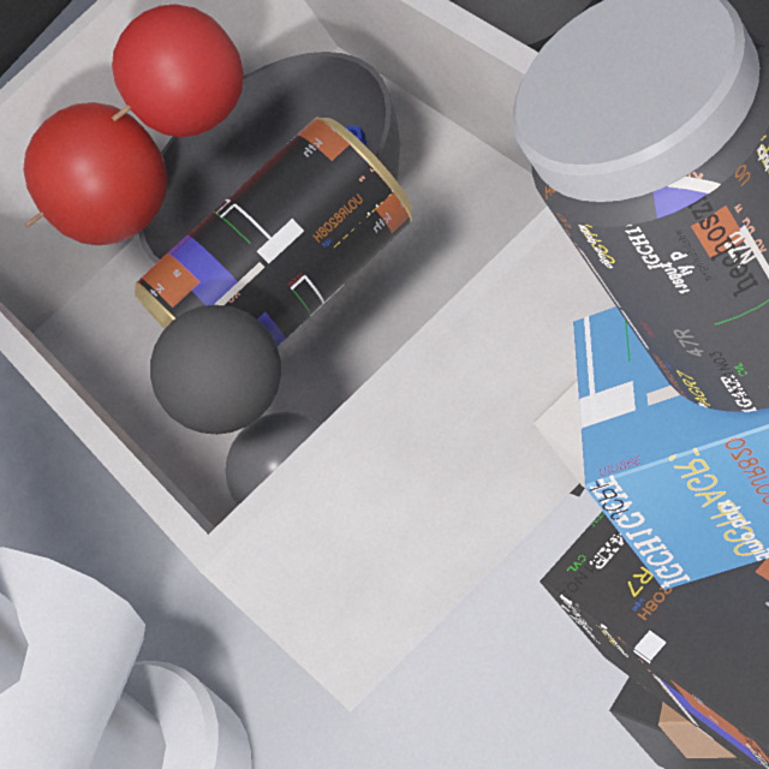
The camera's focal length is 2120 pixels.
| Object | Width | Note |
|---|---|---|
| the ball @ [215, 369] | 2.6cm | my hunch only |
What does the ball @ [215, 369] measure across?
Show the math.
Depth ≈ 91.6 cm
Endpoints: (150, 370), (280, 370)
Size in pixels = 280 - 150 = 130 px
True size = depth · size in pixels / focal length = 91.6 · 130 / 2120 = 5.6 cm
